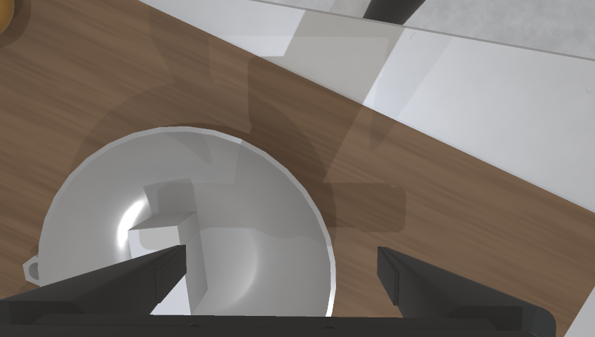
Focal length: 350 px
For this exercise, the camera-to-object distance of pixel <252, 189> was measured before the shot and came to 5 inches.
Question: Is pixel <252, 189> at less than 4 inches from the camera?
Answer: nope

